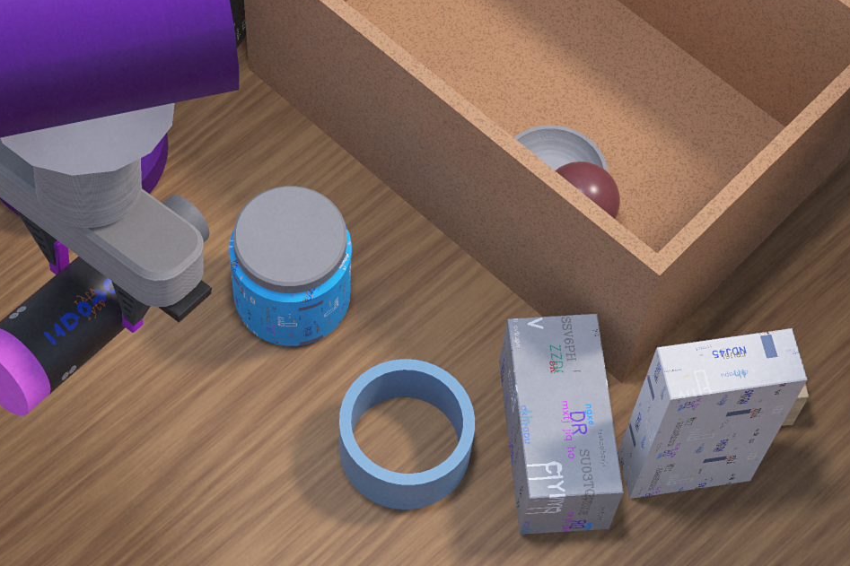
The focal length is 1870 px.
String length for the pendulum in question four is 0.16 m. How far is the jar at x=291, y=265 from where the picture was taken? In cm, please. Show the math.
Real span ≈ 11.8 cm
Edge pixels: (289, 186), (289, 345)
Span in the image = 345 - 186 = 159 px
Depth = focal length * real span / span in the image = 1870 * 11.8 / 159 = 138.8 cm
